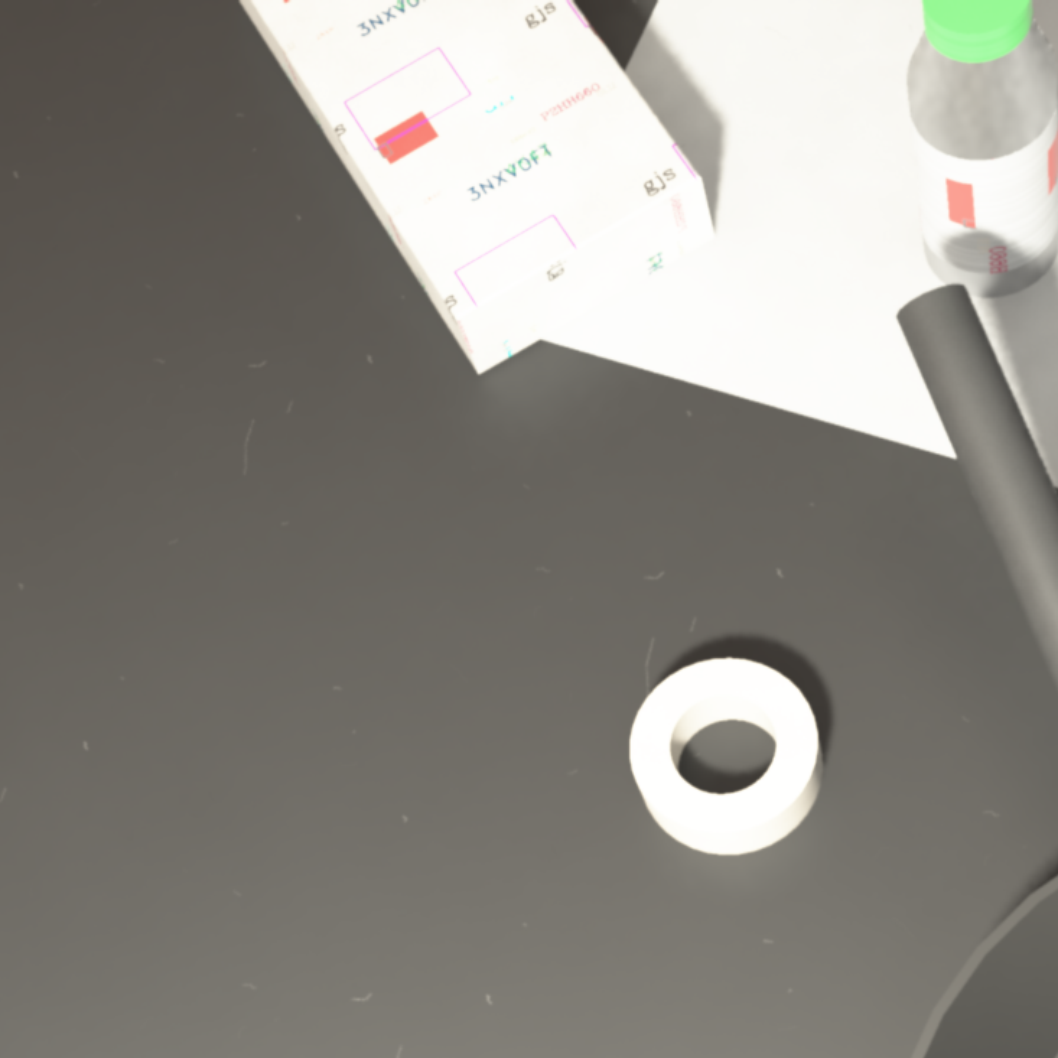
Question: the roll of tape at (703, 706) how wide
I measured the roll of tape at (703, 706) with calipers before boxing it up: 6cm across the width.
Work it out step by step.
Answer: Physical span: about 6.0 cm (as stated)
No estimate is needed, so the answer is 6.0 cm.
